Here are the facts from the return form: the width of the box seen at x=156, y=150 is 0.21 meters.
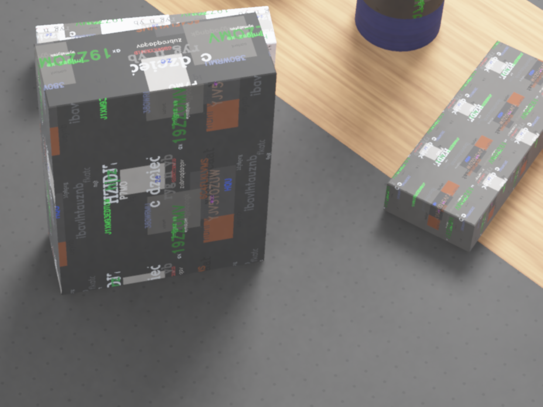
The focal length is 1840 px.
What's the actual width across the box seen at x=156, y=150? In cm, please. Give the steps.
Actual size: about 21.0 cm (from the question)
No estimate is needed, so the answer is 21.0 cm.
